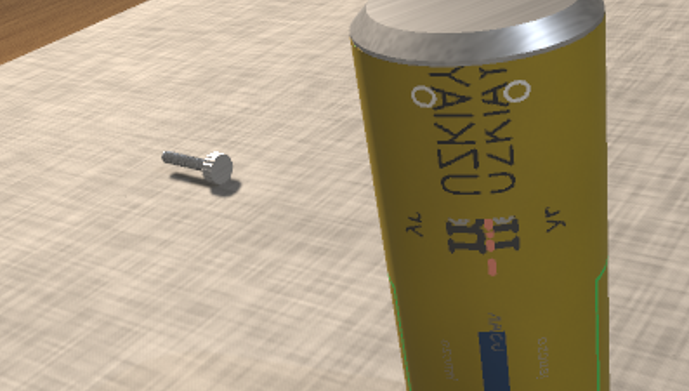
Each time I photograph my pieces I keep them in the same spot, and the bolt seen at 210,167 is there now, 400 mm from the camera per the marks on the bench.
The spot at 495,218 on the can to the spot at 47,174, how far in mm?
315
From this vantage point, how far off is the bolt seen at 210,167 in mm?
400
